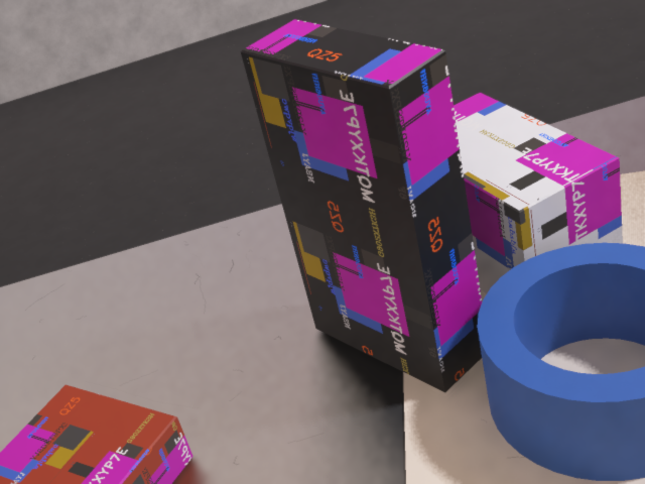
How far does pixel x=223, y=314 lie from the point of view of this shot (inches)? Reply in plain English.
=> The z-distance from the camera to pixel x=223, y=314 is 23 inches.
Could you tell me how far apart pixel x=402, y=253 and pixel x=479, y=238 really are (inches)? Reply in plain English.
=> The straight-line distance between pixel x=402, y=253 and pixel x=479, y=238 is 3.4 inches.
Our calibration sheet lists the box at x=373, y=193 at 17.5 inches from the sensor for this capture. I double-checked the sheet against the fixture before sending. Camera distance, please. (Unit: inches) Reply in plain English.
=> The box at x=373, y=193 is at a depth of 17.5 inches.
